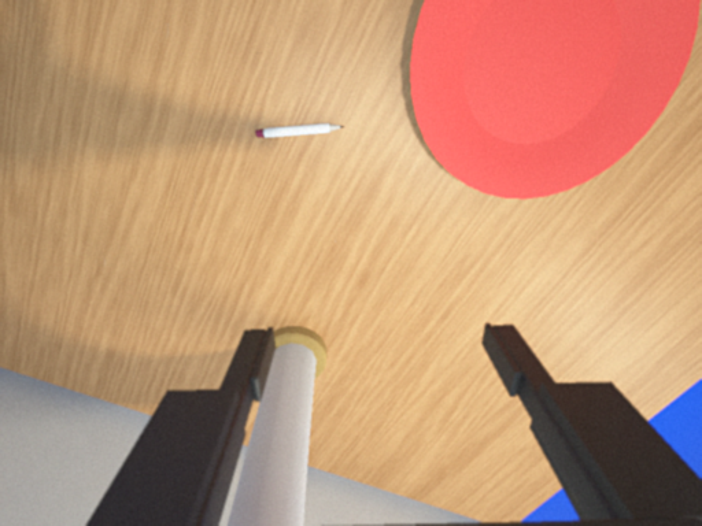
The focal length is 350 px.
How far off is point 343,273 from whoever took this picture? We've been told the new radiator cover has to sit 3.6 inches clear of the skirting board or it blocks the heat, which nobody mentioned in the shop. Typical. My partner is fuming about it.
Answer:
17.7 inches
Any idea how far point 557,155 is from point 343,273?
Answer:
10.8 inches
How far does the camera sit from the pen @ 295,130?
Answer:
14.4 inches
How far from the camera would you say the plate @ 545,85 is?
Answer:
14.1 inches
